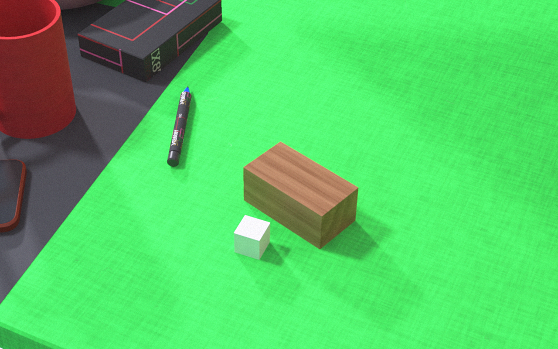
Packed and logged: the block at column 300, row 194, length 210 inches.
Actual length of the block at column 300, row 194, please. I think there's been a mix-up: it looks like 3.3 inches, not 210 inches.
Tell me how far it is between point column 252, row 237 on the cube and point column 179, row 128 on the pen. 5.7 inches
